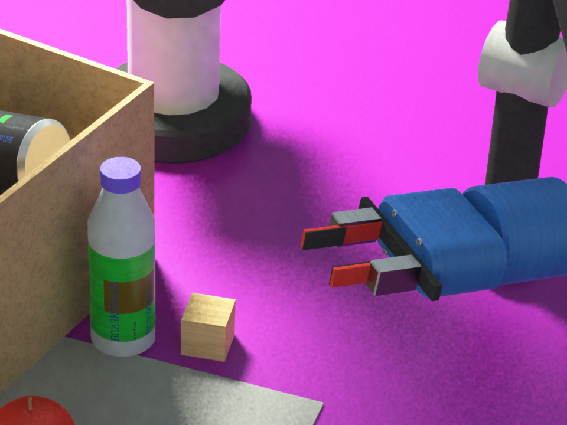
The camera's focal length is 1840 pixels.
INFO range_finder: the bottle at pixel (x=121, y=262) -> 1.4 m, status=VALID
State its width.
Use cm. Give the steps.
Distance from the camera ~ 140.0 cm (given)
Edge pixels: (88, 256), (155, 256)
Size in pixels = 155 - 88 = 67 px
True size = distance from the camera * size in pixels / focal length = 140.0 * 67 / 1840 = 5.1 cm
